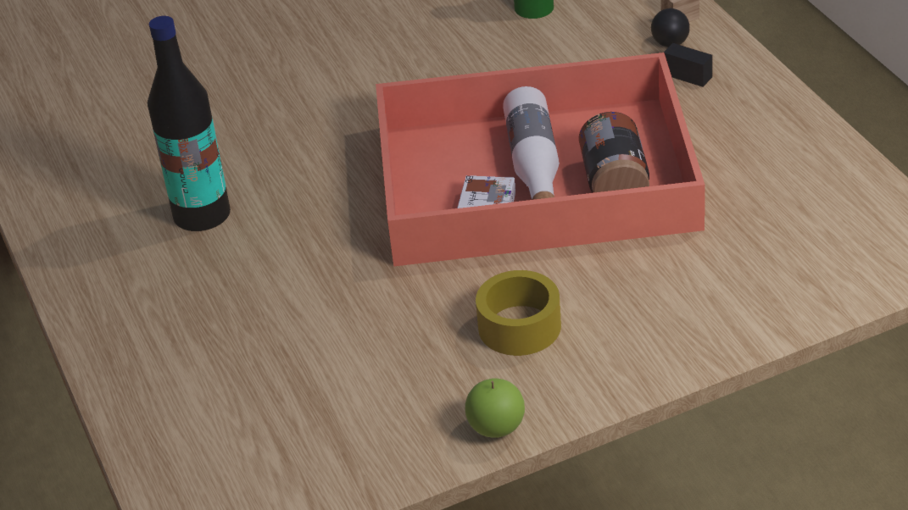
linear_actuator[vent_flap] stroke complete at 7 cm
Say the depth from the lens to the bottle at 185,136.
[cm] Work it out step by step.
Real size ≈ 7.4 cm
Edges: (153, 129), (211, 117)
Size in pixels = sqrt((211 - 153)^2 + (129 - 117)^2) = 59 px
Focal length ≈ 1840 px
Depth = focal length * real size / size in pixels = 1840 * 7.4 / 59 = 230.8 cm
